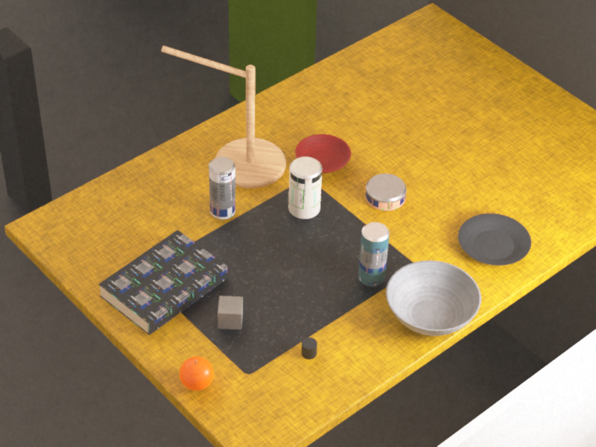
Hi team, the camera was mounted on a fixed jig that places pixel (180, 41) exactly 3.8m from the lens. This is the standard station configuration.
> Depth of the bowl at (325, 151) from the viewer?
2.43m
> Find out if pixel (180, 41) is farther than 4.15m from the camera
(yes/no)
No
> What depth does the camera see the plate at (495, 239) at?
2.29m
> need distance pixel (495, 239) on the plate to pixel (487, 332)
0.83m
